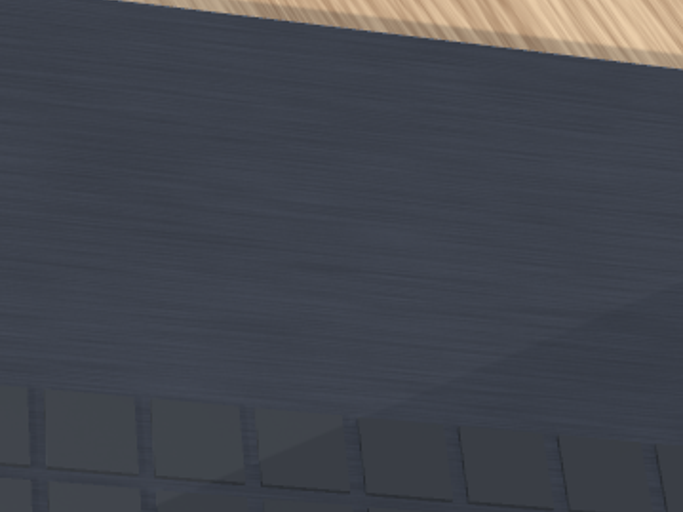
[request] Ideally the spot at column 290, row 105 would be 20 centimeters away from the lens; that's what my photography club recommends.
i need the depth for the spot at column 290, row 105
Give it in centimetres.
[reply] 57.9 centimeters
